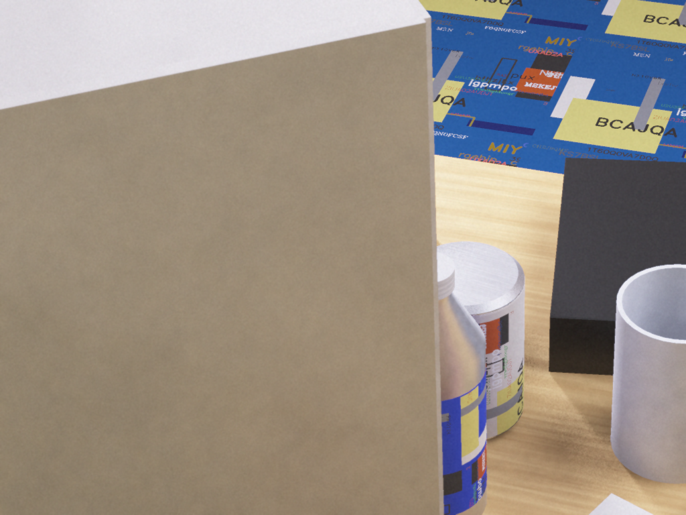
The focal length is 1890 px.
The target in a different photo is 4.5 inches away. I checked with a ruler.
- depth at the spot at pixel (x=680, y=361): 43.6 inches
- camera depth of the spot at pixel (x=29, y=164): 28.3 inches
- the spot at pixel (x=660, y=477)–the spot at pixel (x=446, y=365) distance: 7.3 inches
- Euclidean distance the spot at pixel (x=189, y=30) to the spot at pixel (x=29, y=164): 3.3 inches
